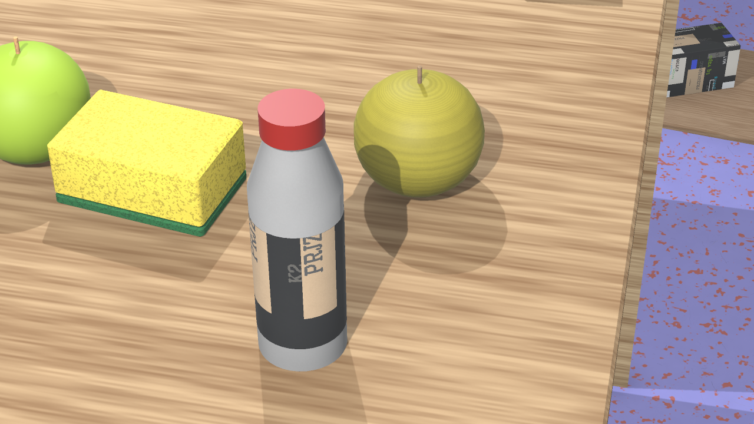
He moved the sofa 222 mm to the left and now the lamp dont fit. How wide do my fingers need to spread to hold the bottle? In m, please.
0.044
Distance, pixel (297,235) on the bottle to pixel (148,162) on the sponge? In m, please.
0.154
